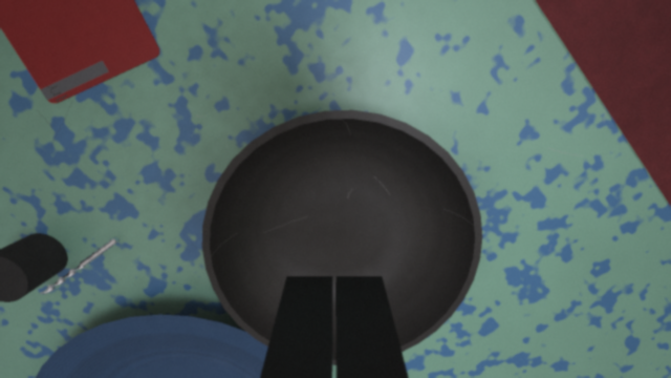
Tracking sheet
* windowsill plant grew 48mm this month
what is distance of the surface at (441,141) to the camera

146mm

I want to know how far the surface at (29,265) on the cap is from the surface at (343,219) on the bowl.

137mm

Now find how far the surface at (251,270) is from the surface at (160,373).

88mm

